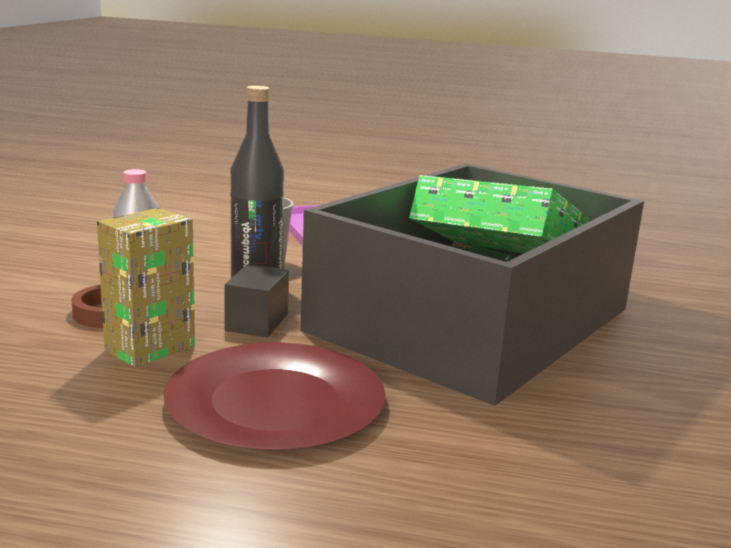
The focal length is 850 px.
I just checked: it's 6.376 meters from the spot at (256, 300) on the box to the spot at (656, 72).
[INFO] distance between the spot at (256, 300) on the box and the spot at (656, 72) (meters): 6.376
